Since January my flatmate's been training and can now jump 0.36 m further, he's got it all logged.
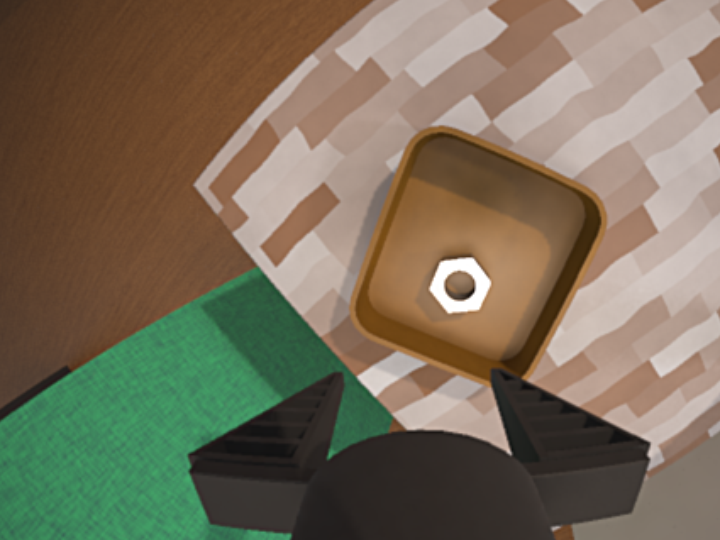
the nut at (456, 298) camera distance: 0.3 m
